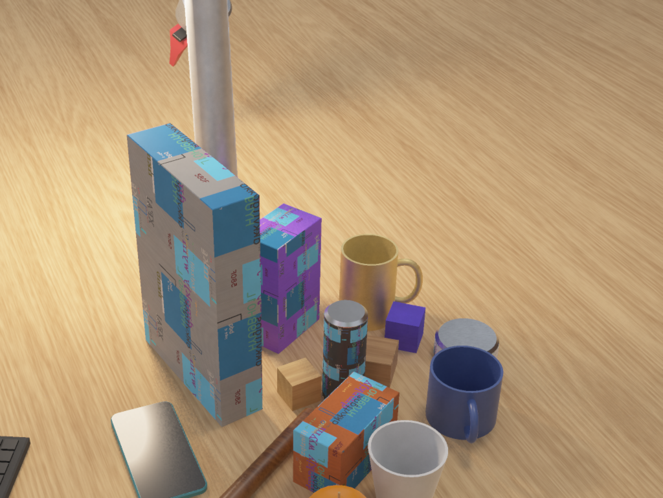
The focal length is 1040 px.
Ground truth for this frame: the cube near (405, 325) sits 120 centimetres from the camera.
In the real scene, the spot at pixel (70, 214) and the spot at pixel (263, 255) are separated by 42.5 centimetres, point to point.
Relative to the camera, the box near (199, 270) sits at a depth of 102.5 centimetres.
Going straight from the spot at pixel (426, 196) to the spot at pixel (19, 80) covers 77.8 centimetres.
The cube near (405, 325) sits 120 centimetres from the camera.
